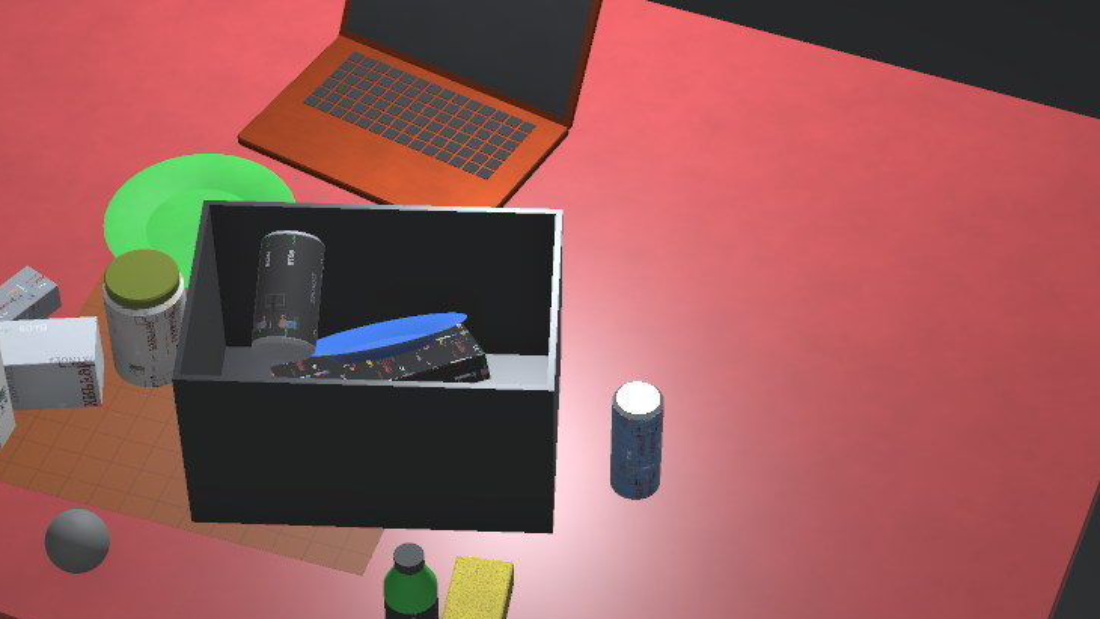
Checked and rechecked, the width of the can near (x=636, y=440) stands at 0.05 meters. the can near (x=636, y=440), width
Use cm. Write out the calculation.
True span = 5.0 cm, as given
There's nothing to calculate: the width is 5.0 cm.
